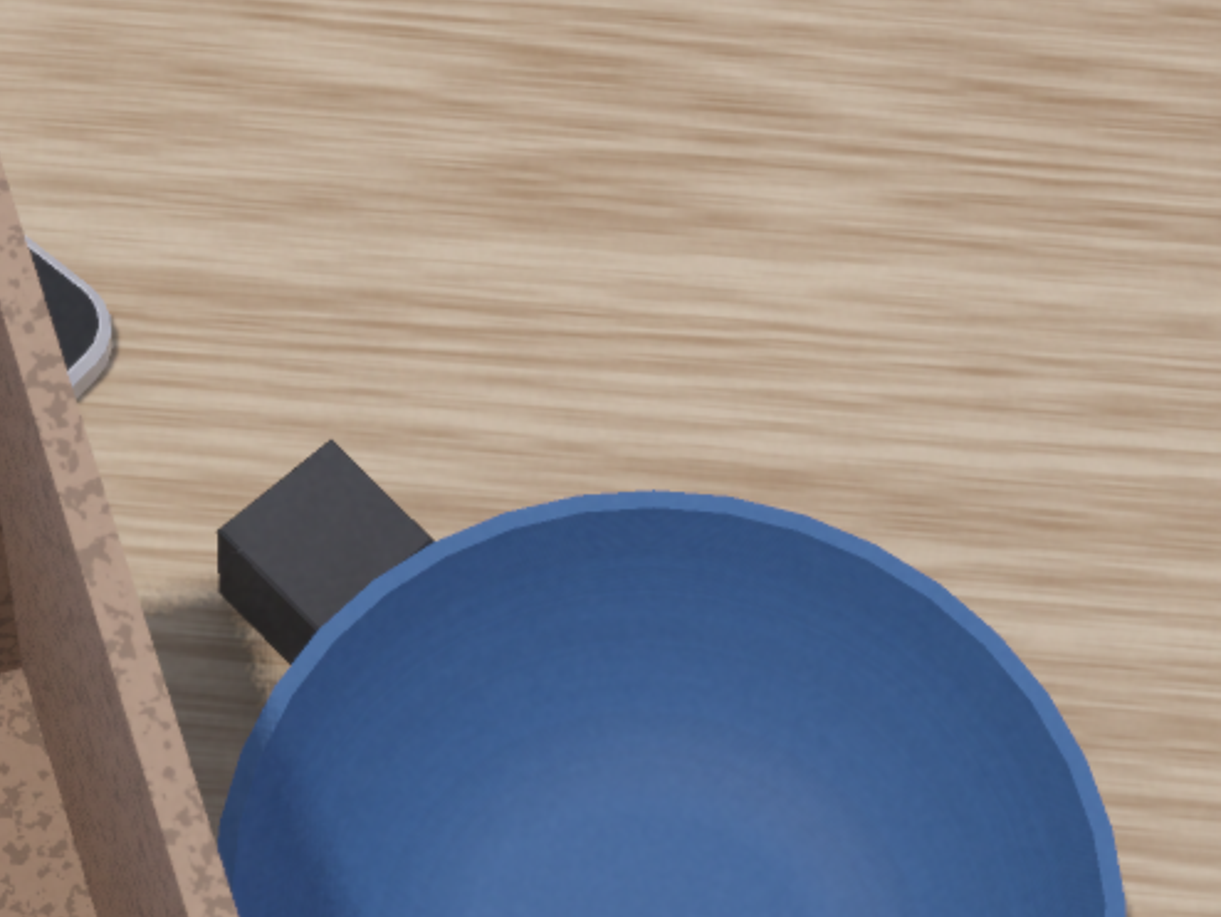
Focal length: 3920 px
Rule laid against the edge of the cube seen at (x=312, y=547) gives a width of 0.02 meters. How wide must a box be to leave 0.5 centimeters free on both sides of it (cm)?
3 centimeters

